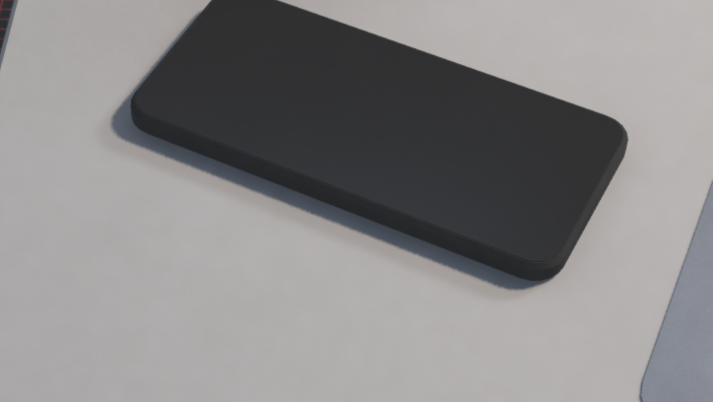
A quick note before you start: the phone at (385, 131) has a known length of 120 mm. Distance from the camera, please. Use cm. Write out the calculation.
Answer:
True size = 12.0 cm, as given
Opposite edges: (173, 45), (594, 209)
Size in pixels = sqrt((594 - 173)**2 + (209 - 45)**2) = 452 px
Focal length ~ 1830 px
Depth = focal length * true size / size in pixels = 1830 * 12.0 / 452 = 48.6 cm
